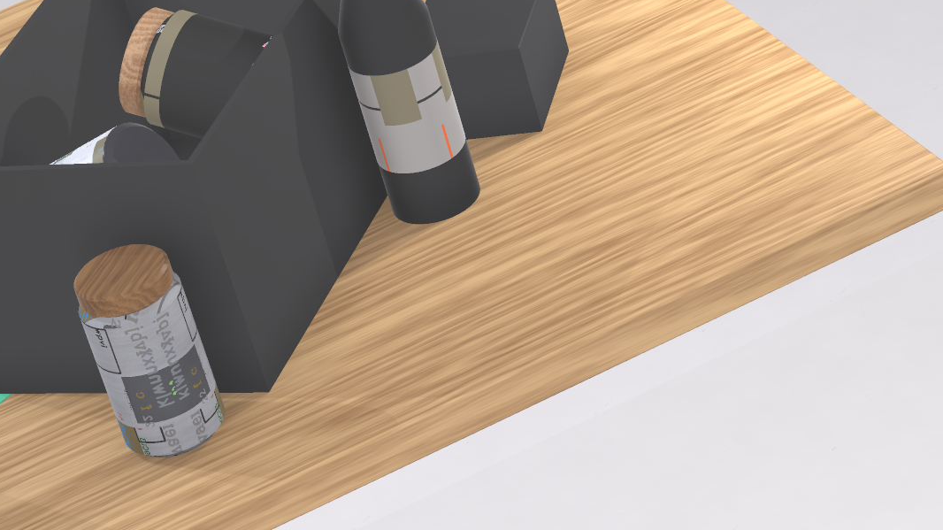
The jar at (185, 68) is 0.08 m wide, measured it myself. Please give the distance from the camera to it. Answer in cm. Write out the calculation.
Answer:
Actual size ≈ 8.0 cm (given)
Edge pixels: (124, 55), (237, 86)
Size in pixels = sqrt((237 - 124)^2 + (86 - 55)^2) = 117 px
Focal length ≈ 3710 px
Distance from the camera = focal length * actual size / size in pixels = 3710 * 8.0 / 117 = 253.7 cm
